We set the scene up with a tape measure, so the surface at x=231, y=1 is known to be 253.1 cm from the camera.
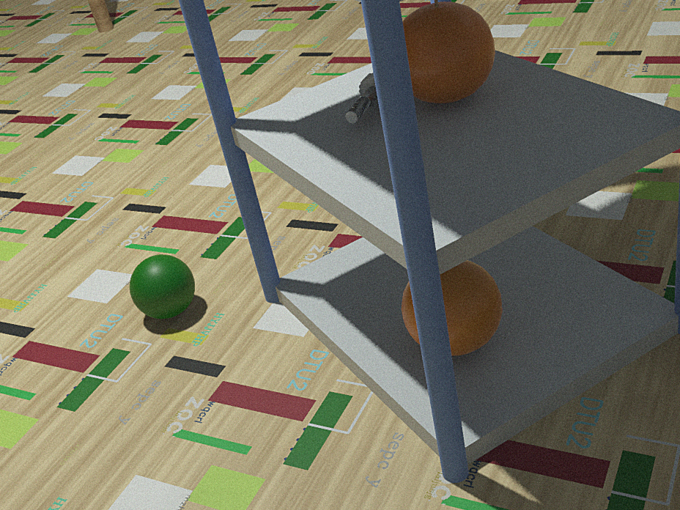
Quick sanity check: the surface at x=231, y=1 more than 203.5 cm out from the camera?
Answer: Yes.
